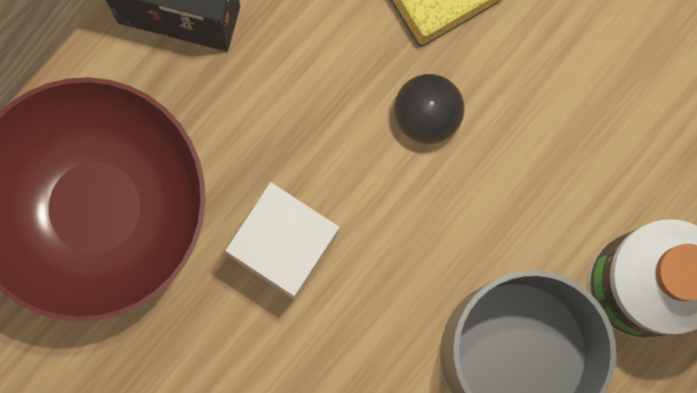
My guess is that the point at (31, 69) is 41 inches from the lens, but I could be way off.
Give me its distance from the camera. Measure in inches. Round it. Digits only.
72

